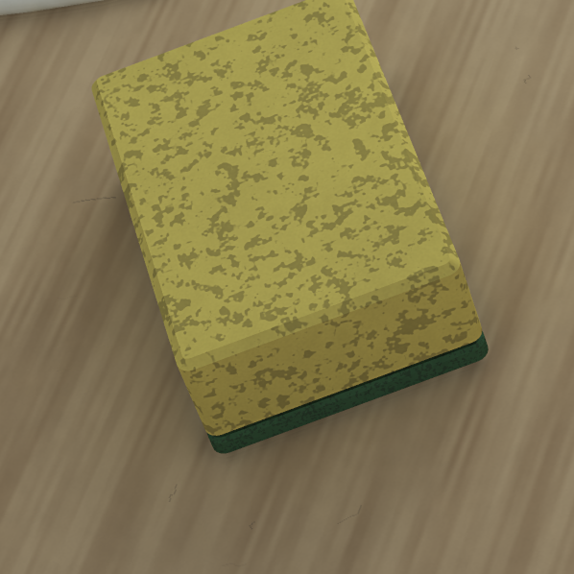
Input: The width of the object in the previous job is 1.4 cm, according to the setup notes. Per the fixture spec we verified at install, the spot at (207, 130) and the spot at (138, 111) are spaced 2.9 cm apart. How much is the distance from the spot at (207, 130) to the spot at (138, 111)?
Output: The distance from the spot at (207, 130) to the spot at (138, 111) is 2.9 cm.
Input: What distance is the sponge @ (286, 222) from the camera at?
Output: The distance between the lens and the sponge @ (286, 222) is 108.7 cm.
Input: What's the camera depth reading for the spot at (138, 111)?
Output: The camera is separated from the spot at (138, 111) by 114 cm.
